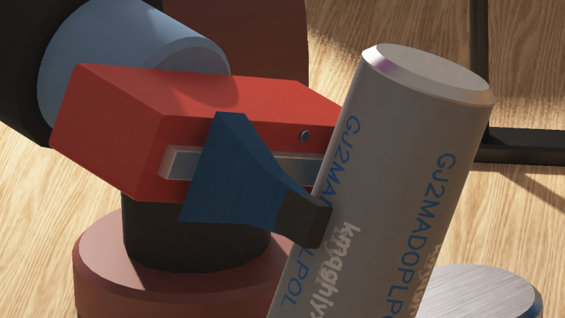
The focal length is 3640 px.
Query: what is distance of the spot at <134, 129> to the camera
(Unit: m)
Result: The spot at <134, 129> has a depth from the camera of 1.37 m.
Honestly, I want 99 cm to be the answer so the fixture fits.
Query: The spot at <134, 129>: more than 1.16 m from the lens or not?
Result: Yes.
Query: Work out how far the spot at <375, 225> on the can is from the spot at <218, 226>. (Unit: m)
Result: From the spot at <375, 225> on the can to the spot at <218, 226> it is 0.59 m.
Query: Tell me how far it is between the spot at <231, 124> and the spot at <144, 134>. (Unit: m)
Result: From the spot at <231, 124> to the spot at <144, 134> it is 0.03 m.
